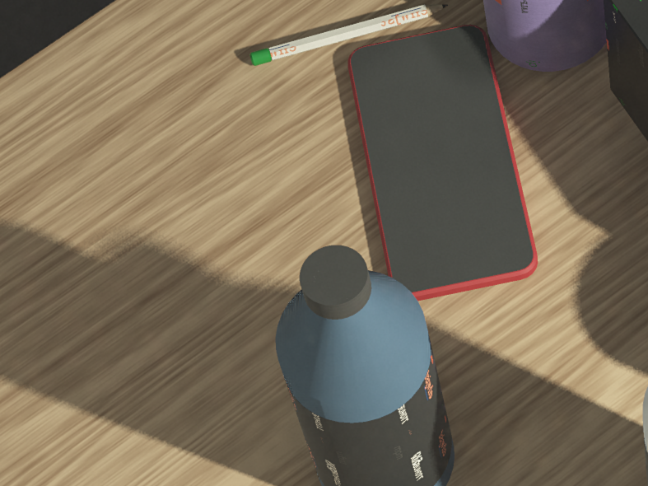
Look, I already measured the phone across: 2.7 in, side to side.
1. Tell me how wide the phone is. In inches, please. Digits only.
2.7
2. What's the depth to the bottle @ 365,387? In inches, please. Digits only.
39.5
